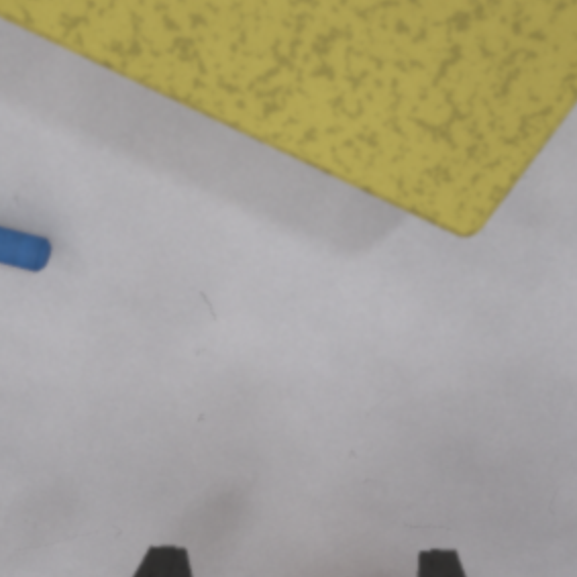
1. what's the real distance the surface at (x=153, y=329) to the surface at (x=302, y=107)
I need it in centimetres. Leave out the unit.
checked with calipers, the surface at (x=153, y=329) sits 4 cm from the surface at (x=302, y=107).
4
